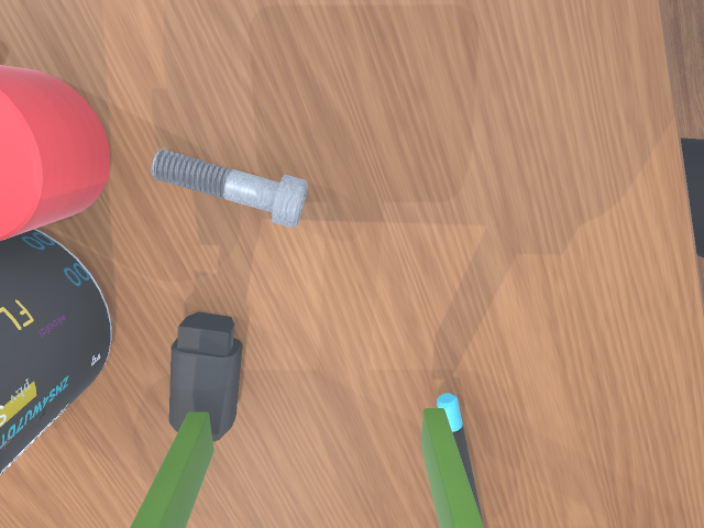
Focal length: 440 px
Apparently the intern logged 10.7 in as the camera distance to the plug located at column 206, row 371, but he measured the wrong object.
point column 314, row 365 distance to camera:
6.6 in
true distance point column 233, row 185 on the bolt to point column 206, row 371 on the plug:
2.5 in
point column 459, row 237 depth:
5.9 in
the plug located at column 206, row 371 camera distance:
5.9 in
